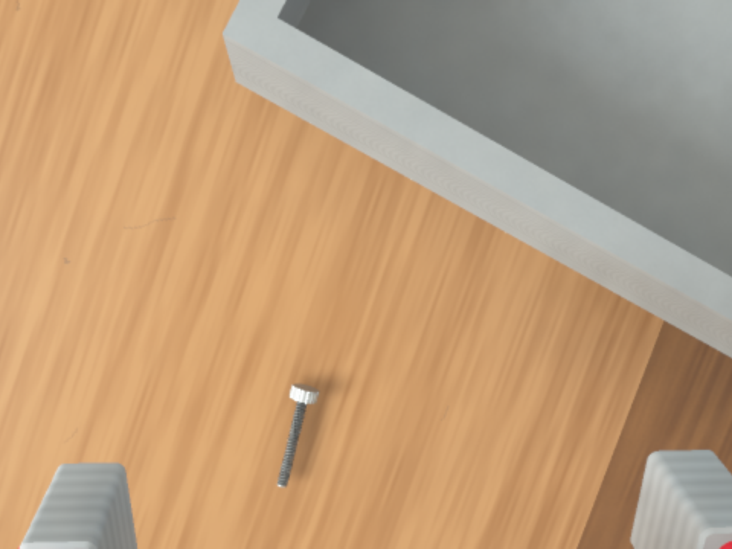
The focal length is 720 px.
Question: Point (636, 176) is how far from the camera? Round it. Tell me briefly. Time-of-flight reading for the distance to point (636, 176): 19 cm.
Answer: Depth: 19 cm.

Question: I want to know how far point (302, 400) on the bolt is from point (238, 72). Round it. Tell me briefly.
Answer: It comes to 8 cm.

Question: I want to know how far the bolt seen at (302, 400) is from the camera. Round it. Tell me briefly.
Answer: 18 cm from the camera.

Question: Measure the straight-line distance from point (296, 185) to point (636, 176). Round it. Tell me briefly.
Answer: Straight line: 9 cm.

